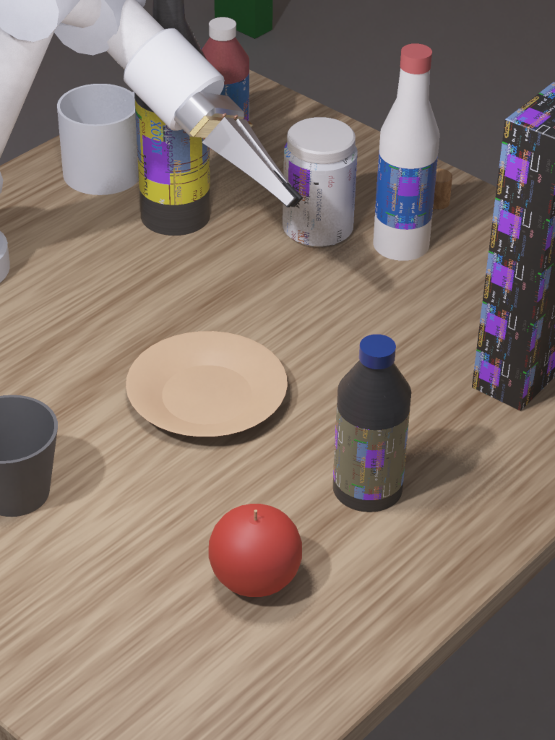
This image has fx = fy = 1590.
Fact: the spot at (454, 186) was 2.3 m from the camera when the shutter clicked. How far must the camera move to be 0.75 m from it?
1.55 m.
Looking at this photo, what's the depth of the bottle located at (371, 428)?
1.71 m.
